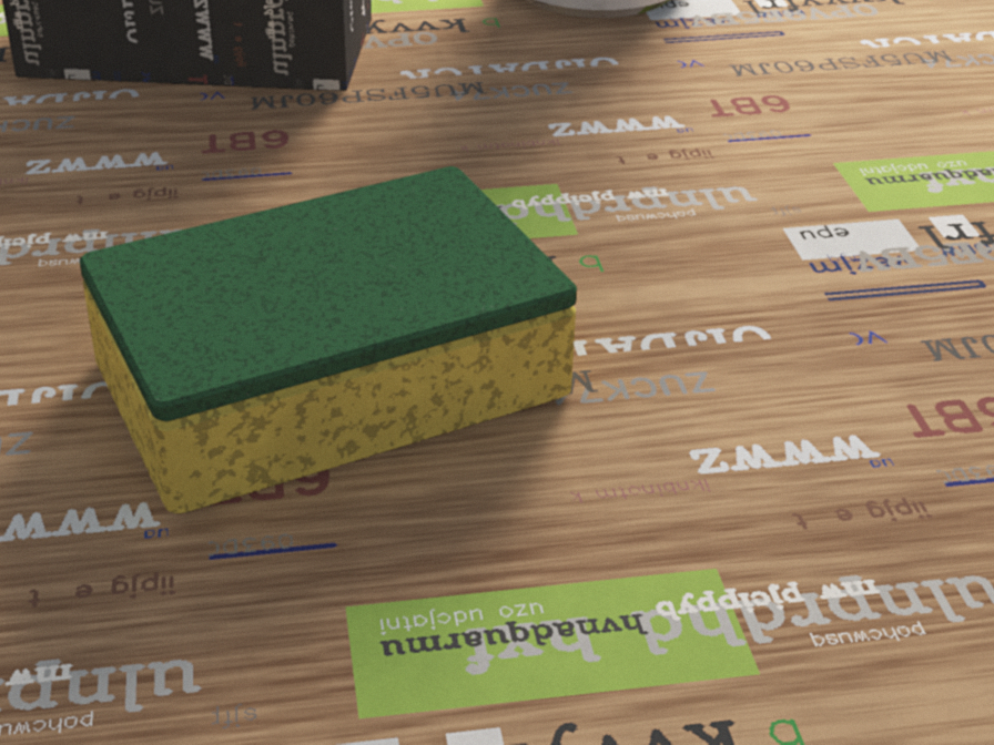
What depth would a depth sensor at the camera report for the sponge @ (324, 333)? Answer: 0.367 metres
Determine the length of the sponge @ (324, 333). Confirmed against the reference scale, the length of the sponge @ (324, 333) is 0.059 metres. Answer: 0.059 metres
